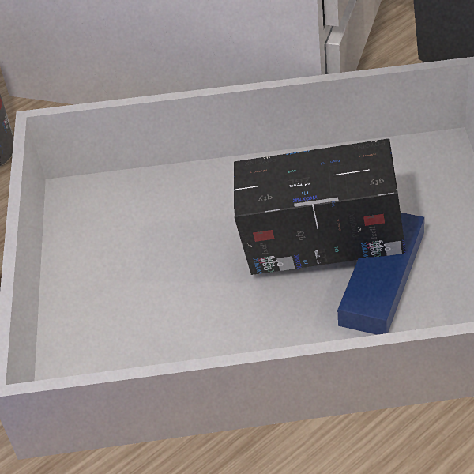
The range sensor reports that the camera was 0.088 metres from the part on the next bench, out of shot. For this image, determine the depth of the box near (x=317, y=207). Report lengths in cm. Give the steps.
Actual span ≈ 12.4 cm
Endpoints: (235, 218), (397, 195)
Span in pixels = √((397 − 235)² + (218 − 195)²) = 164 px
Focal length ≈ 1090 px
Distance = focal length × actual span / span in pixels = 1090 × 12.4 / 164 = 82.4 cm
